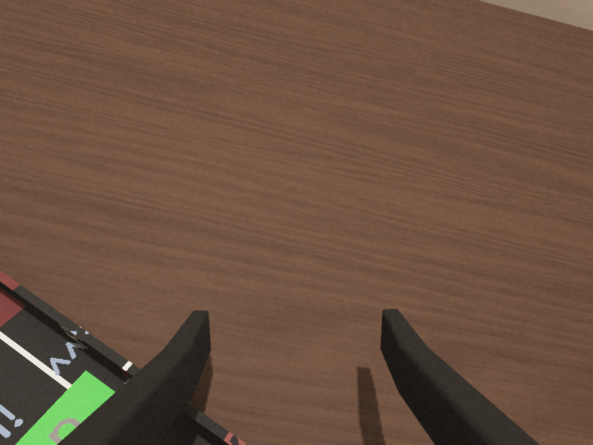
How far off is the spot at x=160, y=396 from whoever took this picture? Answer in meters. ~0.08 m
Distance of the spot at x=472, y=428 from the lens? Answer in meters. ~0.067 m
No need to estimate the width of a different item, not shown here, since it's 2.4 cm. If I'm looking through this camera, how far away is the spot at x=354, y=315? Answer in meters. ~0.151 m
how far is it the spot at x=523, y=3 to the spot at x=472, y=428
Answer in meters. ~0.519 m
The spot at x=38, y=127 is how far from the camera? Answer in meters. ~0.183 m
